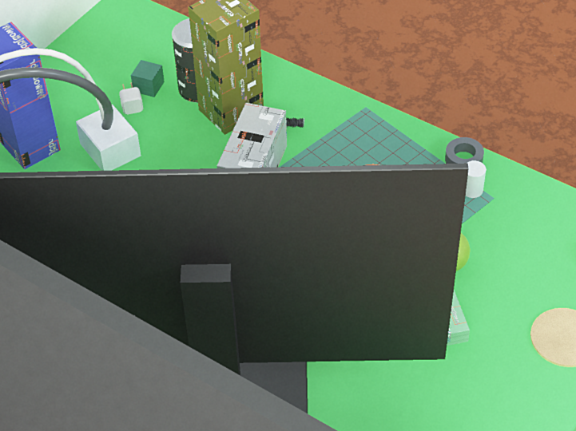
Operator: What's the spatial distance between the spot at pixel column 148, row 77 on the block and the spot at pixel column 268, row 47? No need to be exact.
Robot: 1.5m
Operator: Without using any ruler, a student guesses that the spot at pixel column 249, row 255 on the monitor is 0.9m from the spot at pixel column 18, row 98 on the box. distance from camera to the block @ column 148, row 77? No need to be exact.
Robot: 2m
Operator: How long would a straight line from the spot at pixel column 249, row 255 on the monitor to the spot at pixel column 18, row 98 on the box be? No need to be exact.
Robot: 0.6m
